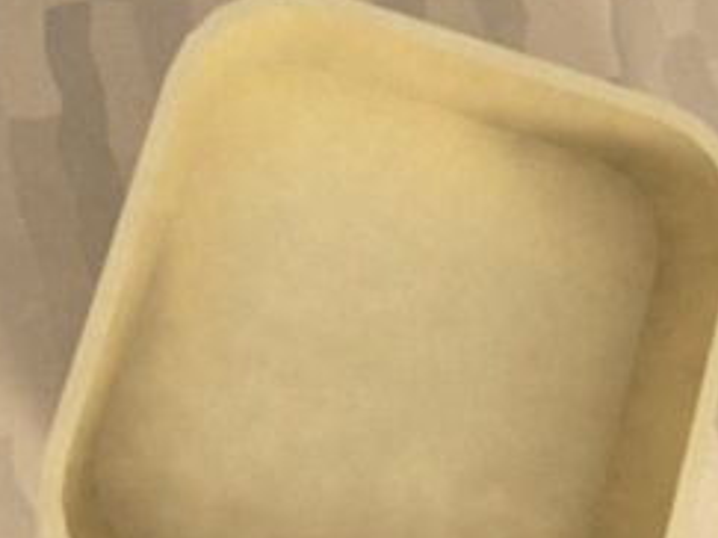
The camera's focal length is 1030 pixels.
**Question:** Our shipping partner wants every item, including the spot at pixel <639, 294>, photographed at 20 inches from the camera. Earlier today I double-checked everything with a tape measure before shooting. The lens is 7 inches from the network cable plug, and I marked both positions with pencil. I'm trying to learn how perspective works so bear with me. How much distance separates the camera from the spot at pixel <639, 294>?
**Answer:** About 11 inches

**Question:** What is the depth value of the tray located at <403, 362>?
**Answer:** About 10 inches

